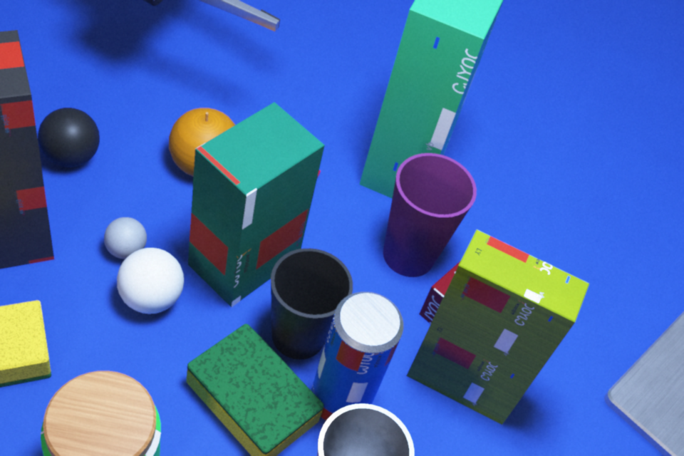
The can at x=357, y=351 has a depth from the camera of 67.4 cm.
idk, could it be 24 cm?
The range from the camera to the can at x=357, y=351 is 67.4 cm.
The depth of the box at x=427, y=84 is 80.8 cm.
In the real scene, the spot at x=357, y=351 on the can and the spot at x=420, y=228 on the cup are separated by 17 cm, point to point.
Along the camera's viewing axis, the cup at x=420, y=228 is 80.7 cm out.
